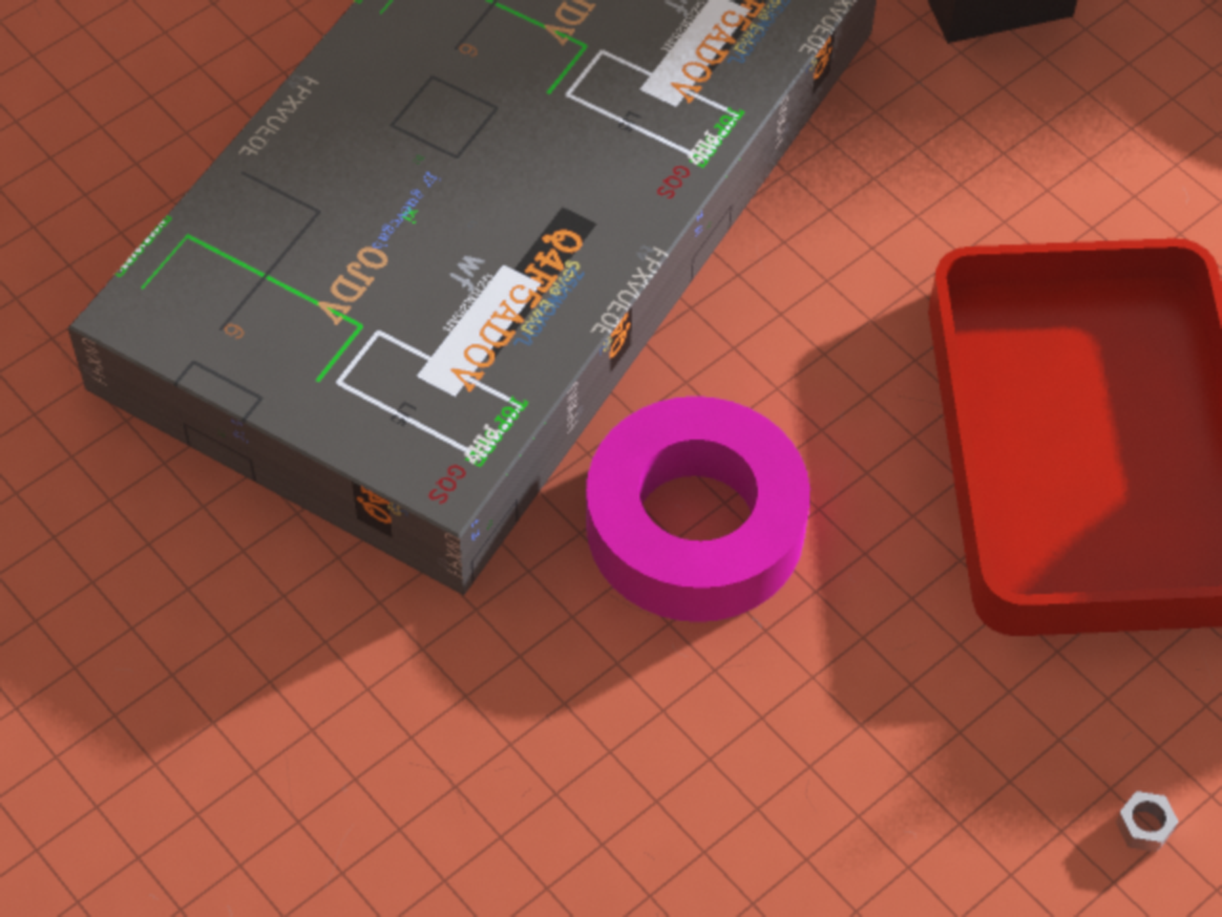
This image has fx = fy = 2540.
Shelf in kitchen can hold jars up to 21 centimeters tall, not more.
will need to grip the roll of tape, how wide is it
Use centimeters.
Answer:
It measures about 5.9 centimeters.
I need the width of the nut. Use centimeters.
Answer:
My estimate is 1.3 centimeters.
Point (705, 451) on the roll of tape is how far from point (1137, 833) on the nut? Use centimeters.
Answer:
approx 15.4 centimeters
